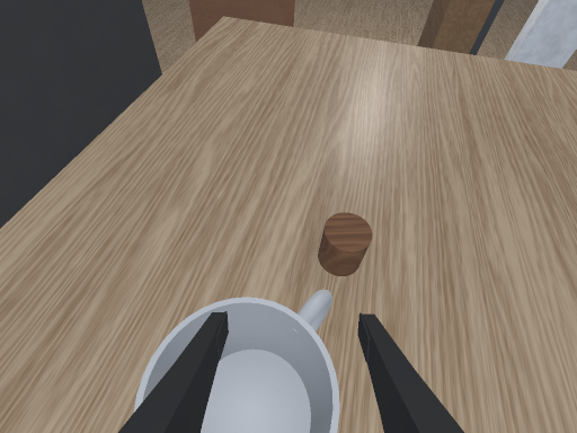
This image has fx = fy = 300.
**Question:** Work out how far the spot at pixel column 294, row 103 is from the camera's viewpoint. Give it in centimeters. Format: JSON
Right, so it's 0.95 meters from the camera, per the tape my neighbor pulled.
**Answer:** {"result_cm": 95}

